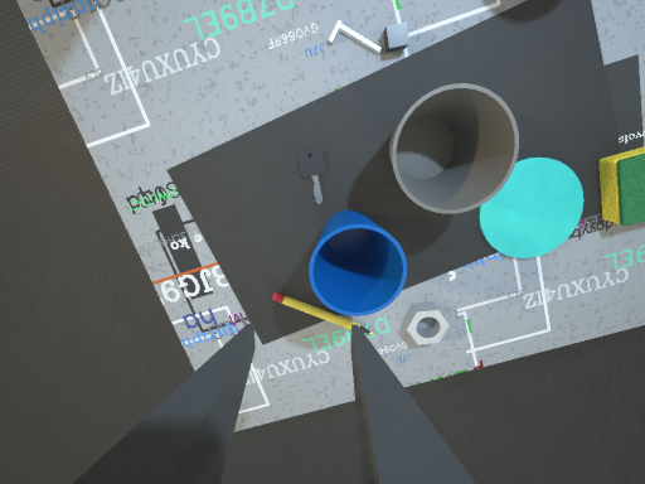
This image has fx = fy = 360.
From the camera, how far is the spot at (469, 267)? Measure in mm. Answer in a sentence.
Measured from the camera, the spot at (469, 267) is 377 mm away.
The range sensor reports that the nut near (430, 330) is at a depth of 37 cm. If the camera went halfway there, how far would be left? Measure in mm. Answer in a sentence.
That comes to 185 mm.
